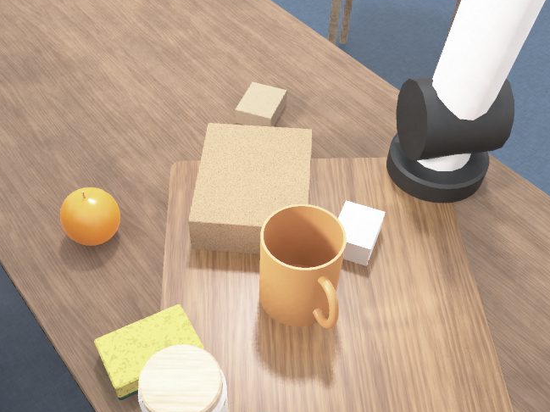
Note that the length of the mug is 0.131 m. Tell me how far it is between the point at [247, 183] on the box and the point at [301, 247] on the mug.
0.106 m
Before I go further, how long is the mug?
0.131 m
